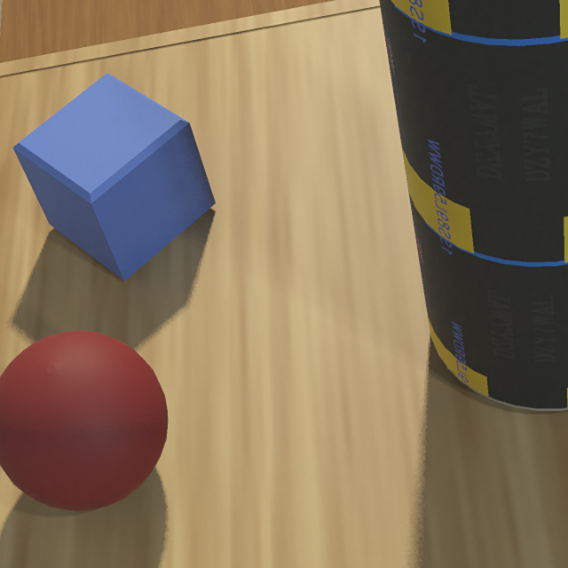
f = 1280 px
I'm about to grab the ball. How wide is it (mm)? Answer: About 38 mm
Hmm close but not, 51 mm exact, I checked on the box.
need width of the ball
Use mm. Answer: 51 mm
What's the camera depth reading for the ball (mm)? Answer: About 353 mm
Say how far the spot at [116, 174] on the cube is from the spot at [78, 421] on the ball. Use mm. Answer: About 97 mm
